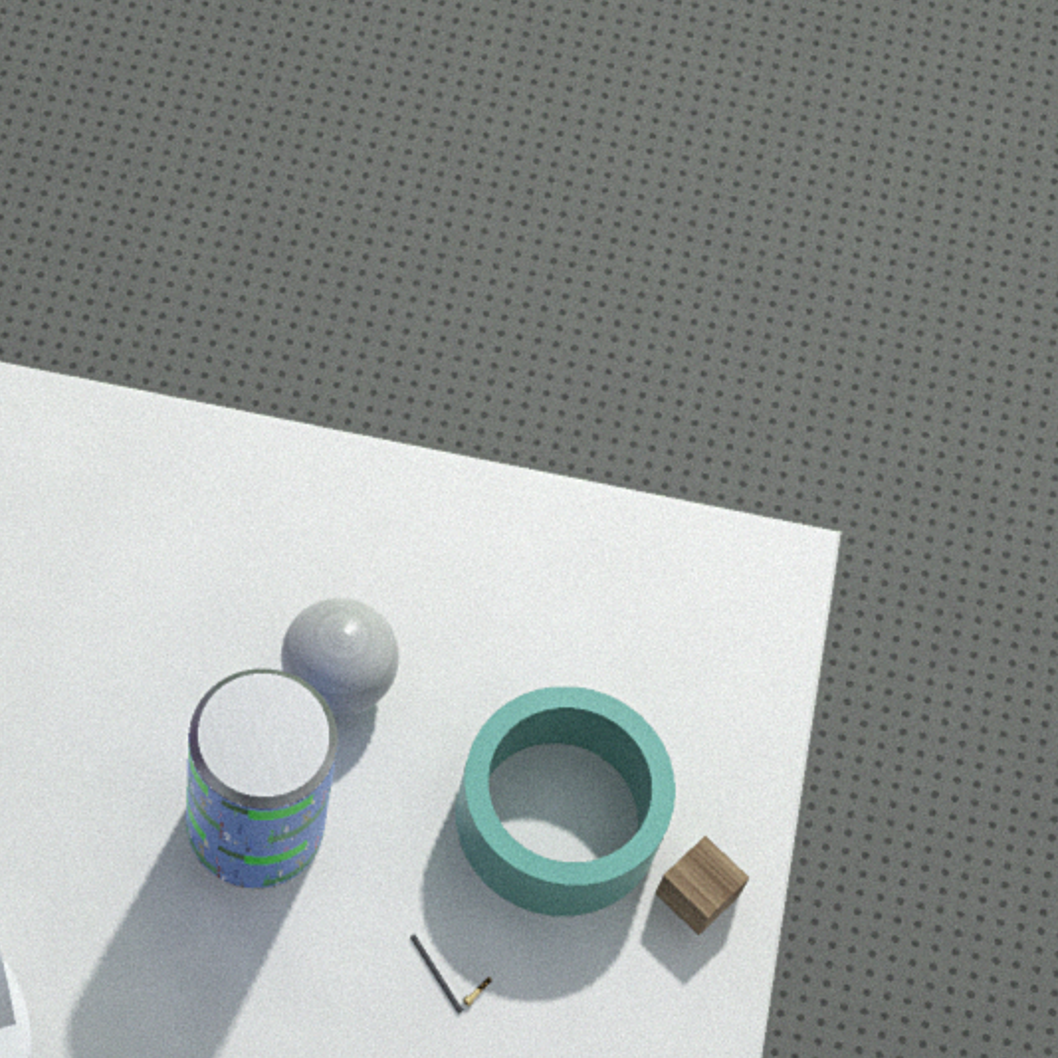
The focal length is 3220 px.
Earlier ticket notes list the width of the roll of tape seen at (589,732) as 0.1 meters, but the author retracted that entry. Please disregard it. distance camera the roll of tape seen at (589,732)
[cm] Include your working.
Real size ≈ 9.6 cm
Edge pixels: (466, 768), (665, 835)
Apparent size = √((665 - 466)² + (835 - 768)²) = 210 px
Distance from the camera = focal length · real size / apparent size = 3220 · 9.6 / 210 = 147.2 cm
